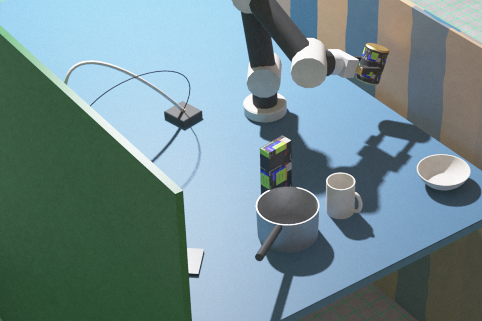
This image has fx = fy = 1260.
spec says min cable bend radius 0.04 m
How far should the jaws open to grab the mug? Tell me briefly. Close to 0.09 m.
